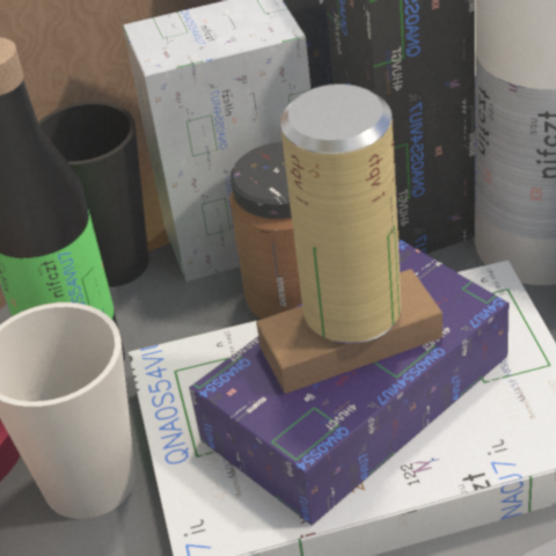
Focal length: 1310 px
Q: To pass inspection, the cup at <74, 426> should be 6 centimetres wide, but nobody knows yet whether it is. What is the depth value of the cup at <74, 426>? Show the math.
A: Actual span ≈ 6.7 cm
Endpoints: (13, 440), (124, 379)
Span in the image = √((124 − 13)² + (440 − 379)²) = 127 px
Depth = focal length × actual span ÷ span in the image = 1310 × 6.7 ÷ 127 = 69.1 cm
